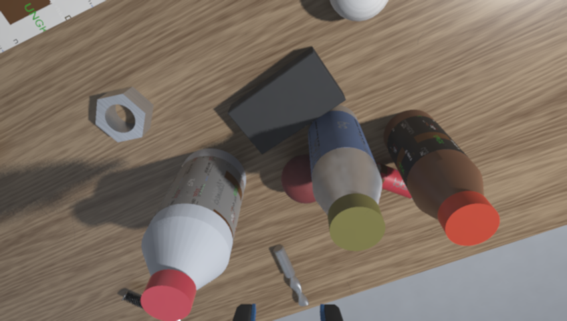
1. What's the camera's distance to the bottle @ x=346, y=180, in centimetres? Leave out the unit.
21.6
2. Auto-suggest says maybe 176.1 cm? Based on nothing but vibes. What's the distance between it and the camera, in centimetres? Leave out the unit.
21.6
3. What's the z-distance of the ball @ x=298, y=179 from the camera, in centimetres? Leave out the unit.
30.4
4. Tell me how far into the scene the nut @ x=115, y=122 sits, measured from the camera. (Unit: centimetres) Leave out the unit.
31.6
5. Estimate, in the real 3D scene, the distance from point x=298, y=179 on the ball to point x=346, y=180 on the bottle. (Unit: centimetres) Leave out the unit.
9.1
